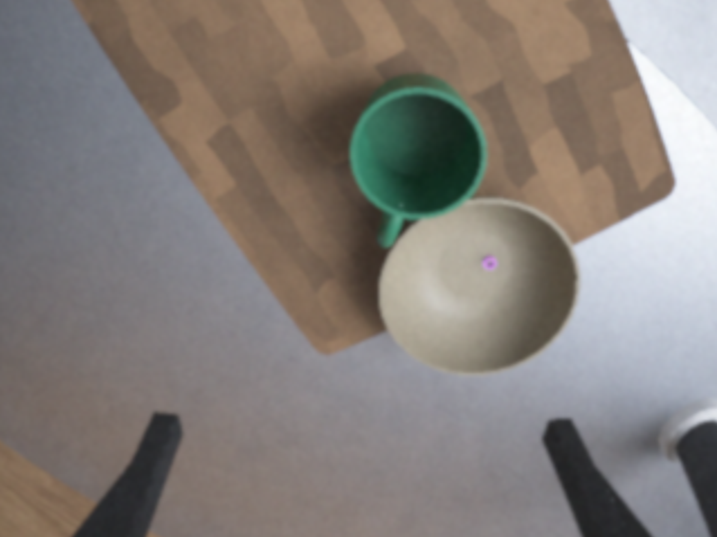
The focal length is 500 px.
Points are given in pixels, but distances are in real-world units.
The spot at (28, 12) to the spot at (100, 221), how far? 20.4 cm
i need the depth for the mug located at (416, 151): 35.6 cm
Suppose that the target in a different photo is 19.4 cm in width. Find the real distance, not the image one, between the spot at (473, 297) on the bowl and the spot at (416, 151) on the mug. 13.3 cm
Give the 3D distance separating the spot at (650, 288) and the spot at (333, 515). 45.6 cm
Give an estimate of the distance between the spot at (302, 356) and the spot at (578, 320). 25.5 cm
